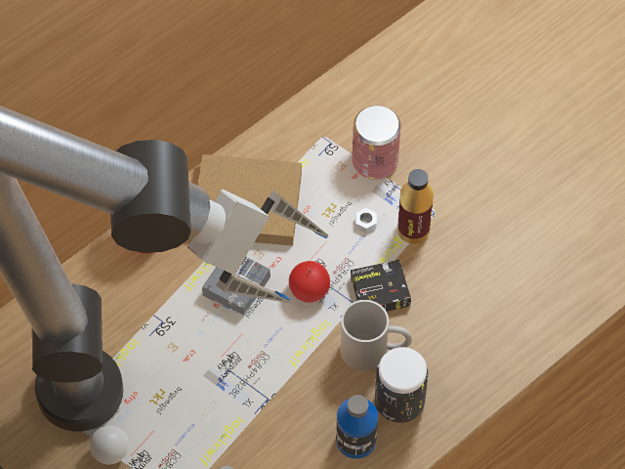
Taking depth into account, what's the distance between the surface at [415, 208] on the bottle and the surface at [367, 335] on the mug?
Between the surface at [415, 208] on the bottle and the surface at [367, 335] on the mug, the distance is 0.21 meters.

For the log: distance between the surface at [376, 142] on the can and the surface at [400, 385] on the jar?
The vector from the surface at [376, 142] on the can to the surface at [400, 385] on the jar has a length of 0.42 meters.

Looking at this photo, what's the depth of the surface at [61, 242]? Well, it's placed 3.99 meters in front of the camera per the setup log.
The depth at the surface at [61, 242] is 3.99 meters.

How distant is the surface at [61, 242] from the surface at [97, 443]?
Going straight from the surface at [97, 443] to the surface at [61, 242] covers 0.98 meters.

